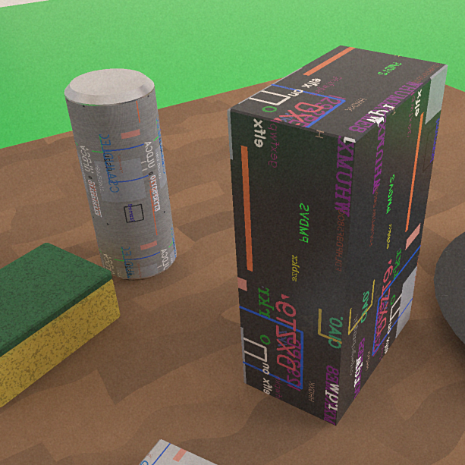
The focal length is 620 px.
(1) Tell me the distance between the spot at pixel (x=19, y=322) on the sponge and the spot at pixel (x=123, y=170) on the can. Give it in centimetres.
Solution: 10.8
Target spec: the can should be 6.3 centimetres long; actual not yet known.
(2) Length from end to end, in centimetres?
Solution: 13.8
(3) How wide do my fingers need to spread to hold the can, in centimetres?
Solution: 5.1
